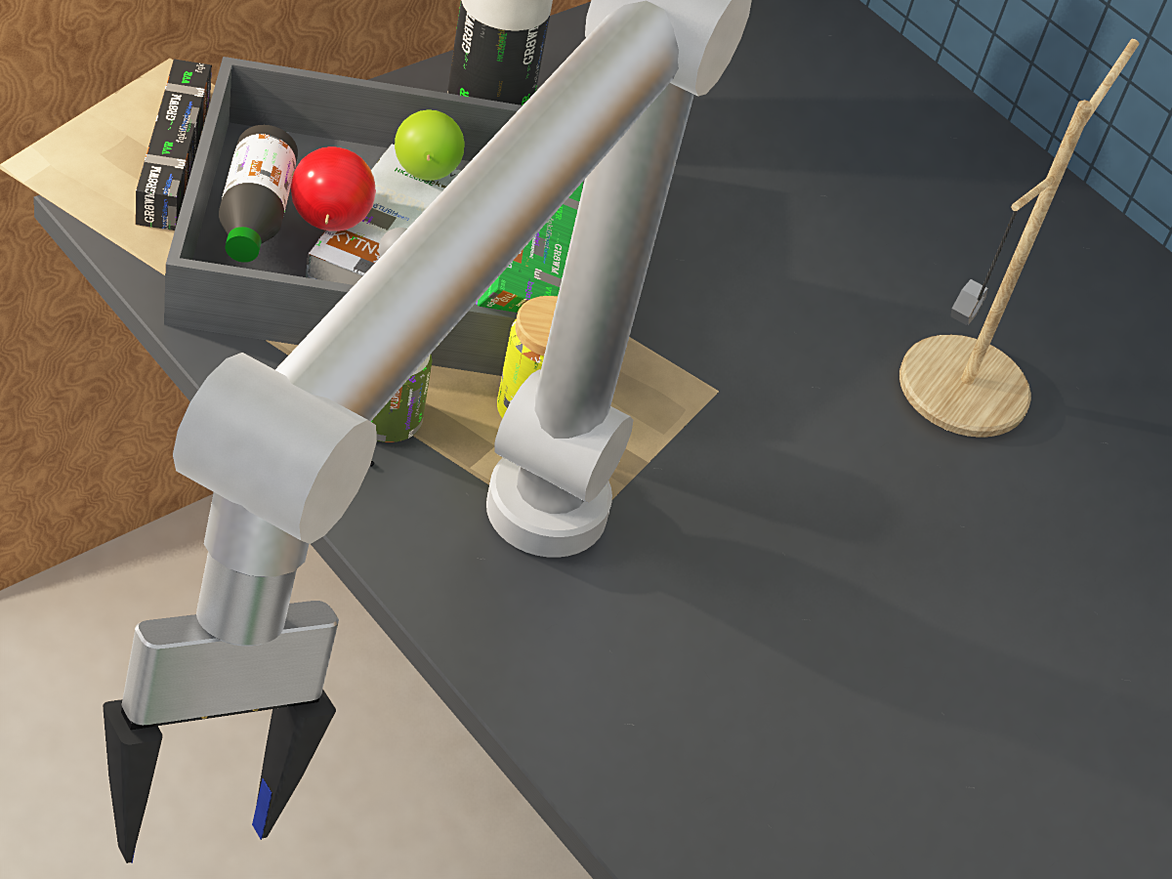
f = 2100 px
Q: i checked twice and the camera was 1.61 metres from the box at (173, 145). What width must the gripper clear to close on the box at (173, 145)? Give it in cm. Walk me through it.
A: Distance = 161.0 cm (as stated)
Edges: (151, 138), (195, 150)
Apparent span = sqrt((195 - 151)^2 + (150 - 138)^2) = 46 px
Real span = distance * apparent span / focal length = 161.0 * 46 / 2100 = 3.5 cm
